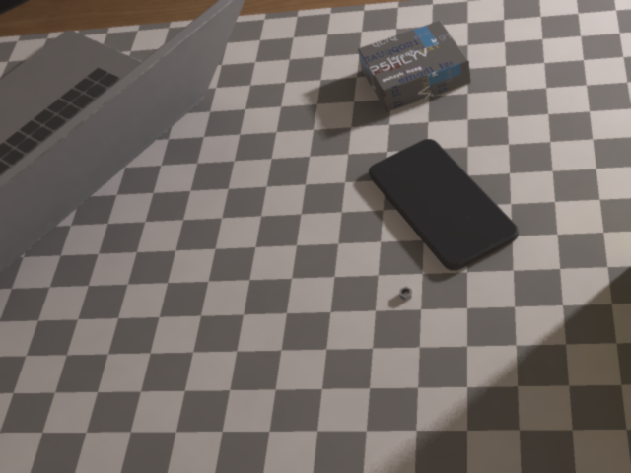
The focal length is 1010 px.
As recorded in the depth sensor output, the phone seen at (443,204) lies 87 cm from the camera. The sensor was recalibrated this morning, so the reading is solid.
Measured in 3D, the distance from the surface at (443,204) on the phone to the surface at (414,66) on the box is 16.8 cm.
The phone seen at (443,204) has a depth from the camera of 87 cm.
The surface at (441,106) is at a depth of 96.5 cm.
